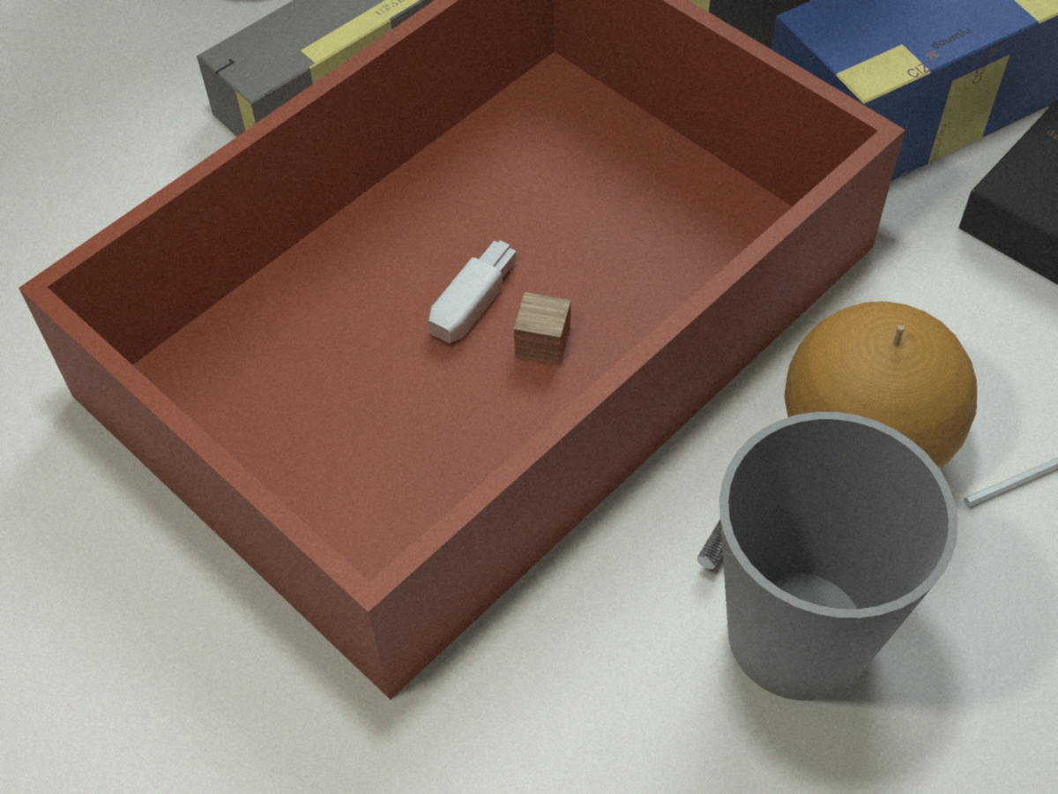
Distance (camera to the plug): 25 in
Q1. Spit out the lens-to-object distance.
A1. 25 in

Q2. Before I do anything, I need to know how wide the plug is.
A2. Approx. 0.7 in

